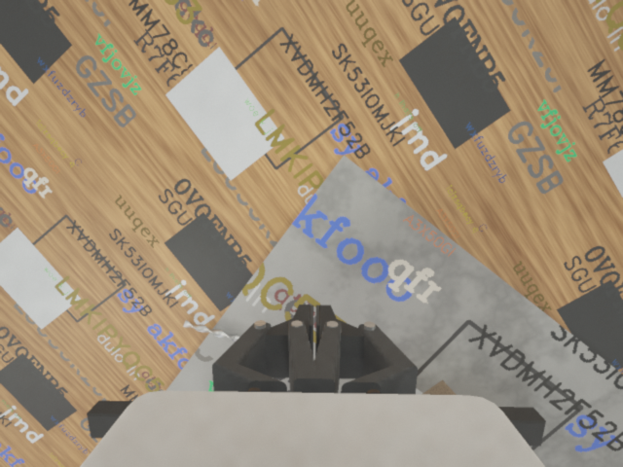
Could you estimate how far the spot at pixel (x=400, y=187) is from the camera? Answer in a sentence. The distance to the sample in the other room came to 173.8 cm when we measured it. I'd say 17.1 cm.
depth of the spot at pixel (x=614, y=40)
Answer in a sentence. It's roughly 15 cm from the lens.
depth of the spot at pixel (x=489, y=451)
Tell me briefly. Estimated at 6.4 cm.
